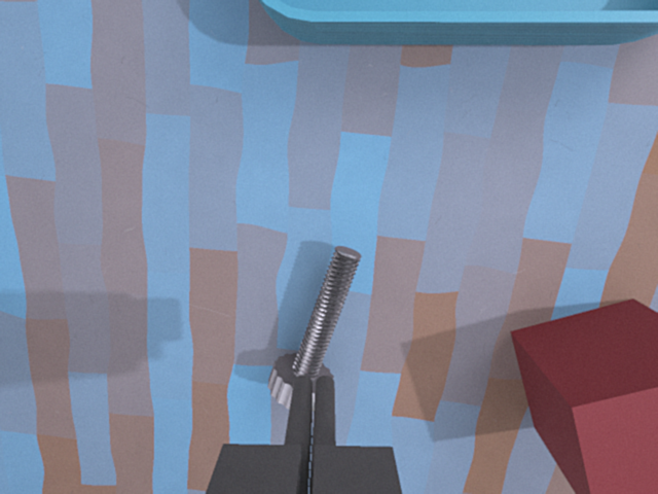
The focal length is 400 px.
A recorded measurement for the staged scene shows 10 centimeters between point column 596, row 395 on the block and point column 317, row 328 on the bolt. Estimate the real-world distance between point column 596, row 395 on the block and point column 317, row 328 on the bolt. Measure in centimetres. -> 10 centimeters
